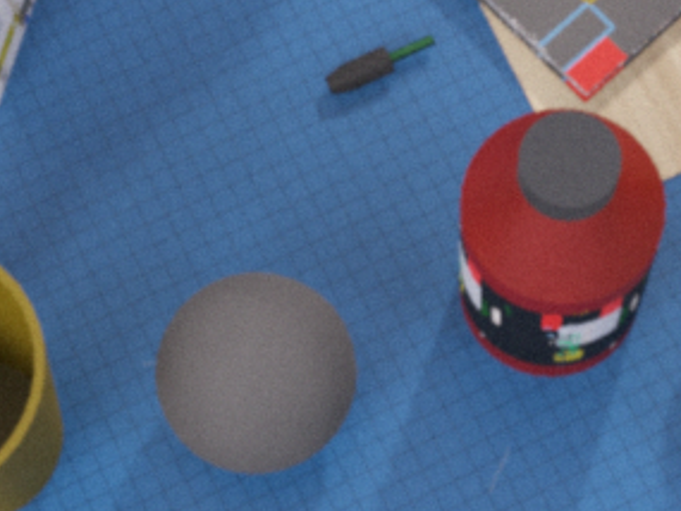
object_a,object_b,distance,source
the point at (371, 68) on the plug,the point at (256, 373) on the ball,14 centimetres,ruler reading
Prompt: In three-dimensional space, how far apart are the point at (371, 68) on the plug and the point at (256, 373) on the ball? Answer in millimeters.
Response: 140

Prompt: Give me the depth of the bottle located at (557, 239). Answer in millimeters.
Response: 594

